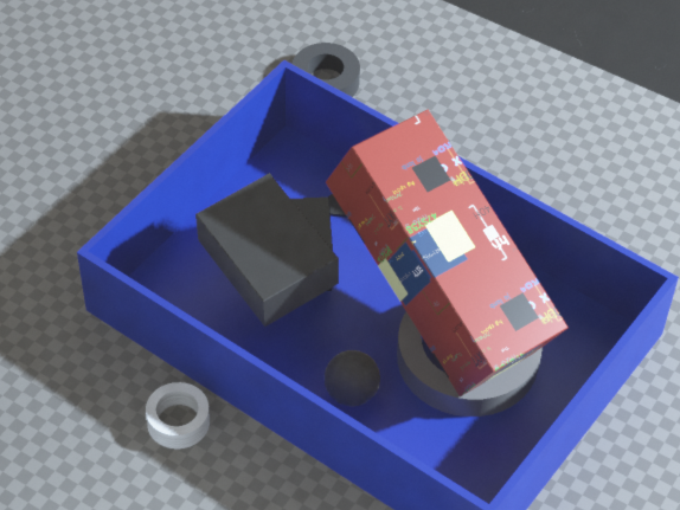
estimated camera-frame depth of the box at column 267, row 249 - 4.3 ft
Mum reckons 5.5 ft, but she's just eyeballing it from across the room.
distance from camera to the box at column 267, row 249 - 4.3 ft
